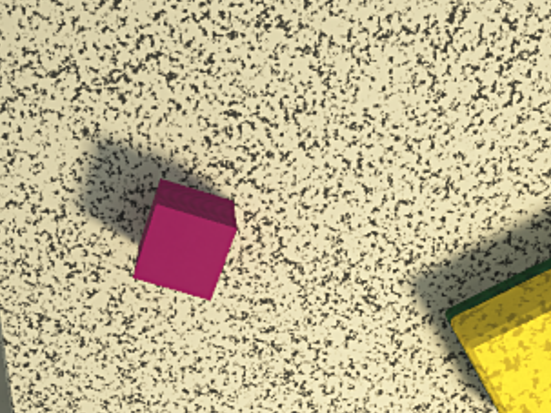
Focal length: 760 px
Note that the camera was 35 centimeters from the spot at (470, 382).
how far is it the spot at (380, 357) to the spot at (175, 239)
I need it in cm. 11.7 centimeters
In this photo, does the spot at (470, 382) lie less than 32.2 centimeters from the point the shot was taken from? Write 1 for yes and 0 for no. 0
